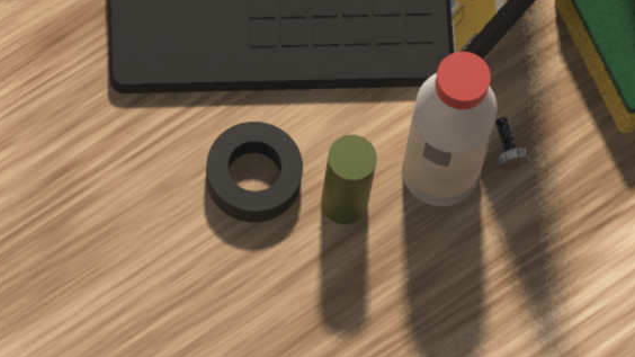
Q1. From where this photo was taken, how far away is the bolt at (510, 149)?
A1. 1.92 m

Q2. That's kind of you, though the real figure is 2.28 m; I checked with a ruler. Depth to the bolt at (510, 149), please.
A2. 2.28 m

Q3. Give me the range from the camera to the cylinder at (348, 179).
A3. 2.19 m

